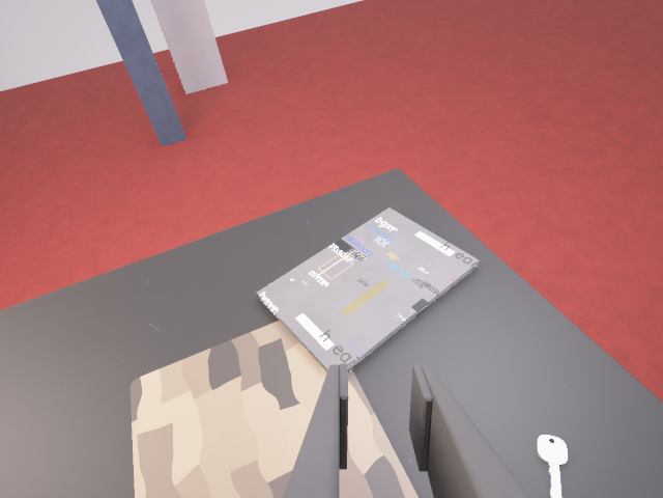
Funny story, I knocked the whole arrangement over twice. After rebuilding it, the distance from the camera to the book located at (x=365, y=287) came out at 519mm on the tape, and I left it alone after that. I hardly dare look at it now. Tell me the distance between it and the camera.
Depth: 519mm.
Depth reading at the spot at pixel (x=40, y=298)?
That's 598mm.
